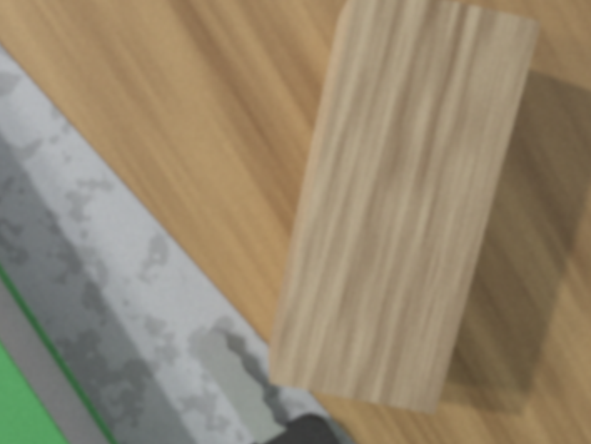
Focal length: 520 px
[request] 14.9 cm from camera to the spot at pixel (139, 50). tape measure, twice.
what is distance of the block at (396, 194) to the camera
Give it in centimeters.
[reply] 12.8
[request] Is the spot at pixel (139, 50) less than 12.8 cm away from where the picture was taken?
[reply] nope
